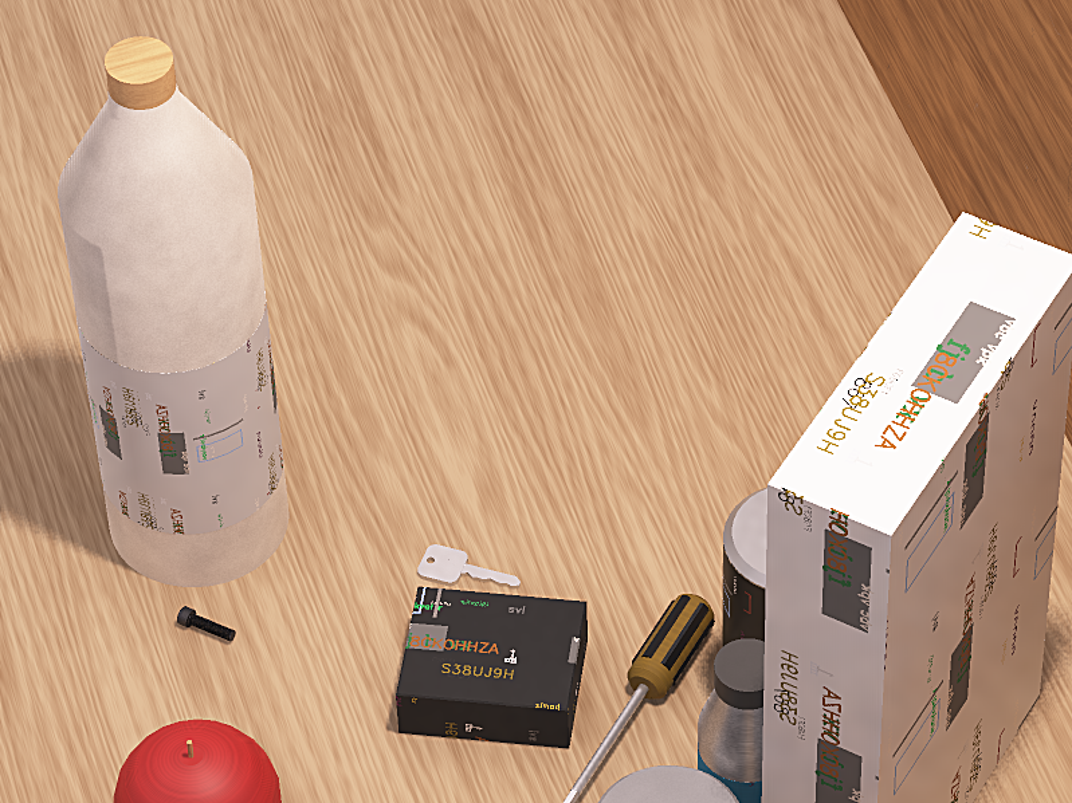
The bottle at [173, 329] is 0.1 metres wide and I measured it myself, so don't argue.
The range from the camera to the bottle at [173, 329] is 2.34 metres.
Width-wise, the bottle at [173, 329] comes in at 0.1 metres.
